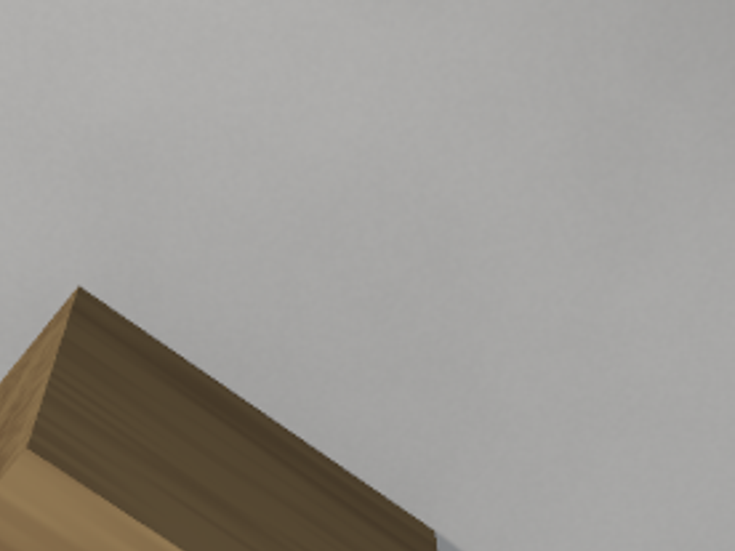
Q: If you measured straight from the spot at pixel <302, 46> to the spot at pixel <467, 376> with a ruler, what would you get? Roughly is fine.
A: 4 cm
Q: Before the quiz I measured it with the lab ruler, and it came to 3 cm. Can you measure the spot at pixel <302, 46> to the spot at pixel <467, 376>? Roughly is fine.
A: 3 cm
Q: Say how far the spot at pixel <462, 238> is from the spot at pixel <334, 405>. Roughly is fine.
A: 2 cm
